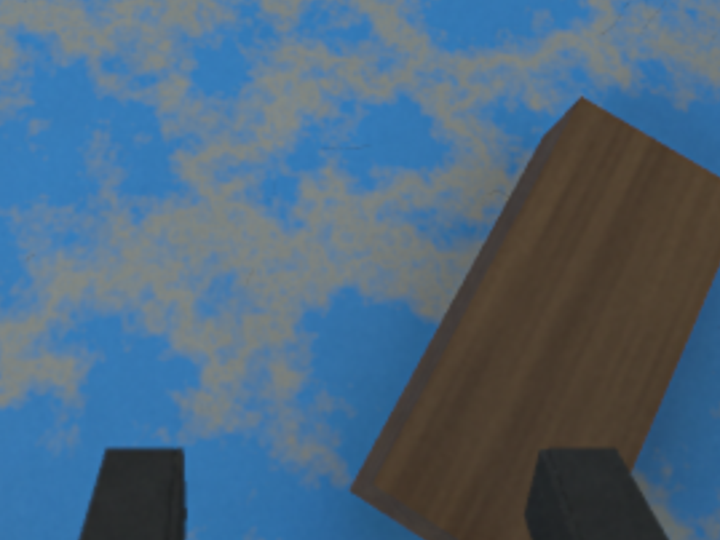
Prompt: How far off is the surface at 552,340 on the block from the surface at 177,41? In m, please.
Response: Approx. 0.102 m

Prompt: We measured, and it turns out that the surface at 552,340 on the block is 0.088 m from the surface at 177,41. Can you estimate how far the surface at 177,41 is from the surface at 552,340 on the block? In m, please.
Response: 0.088 m

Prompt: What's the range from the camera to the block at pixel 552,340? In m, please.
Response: Approx. 0.152 m

